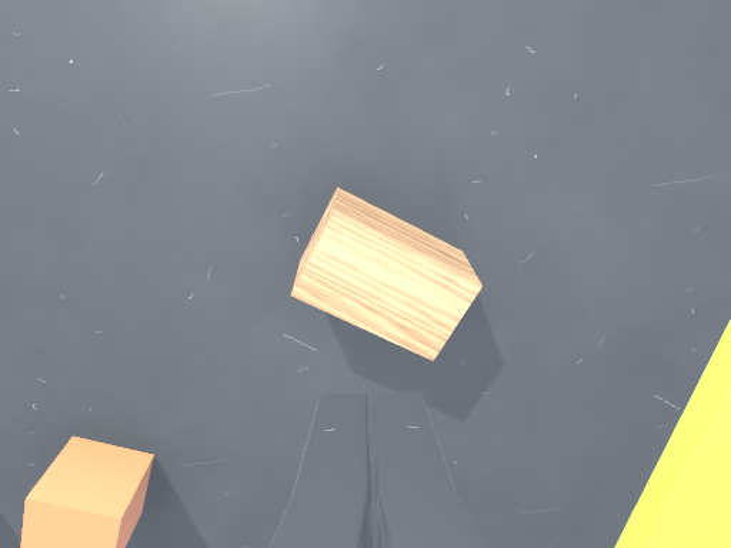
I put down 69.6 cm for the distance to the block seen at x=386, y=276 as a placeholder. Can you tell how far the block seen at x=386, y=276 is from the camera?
18.7 cm

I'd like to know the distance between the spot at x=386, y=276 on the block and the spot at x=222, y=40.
10.6 cm

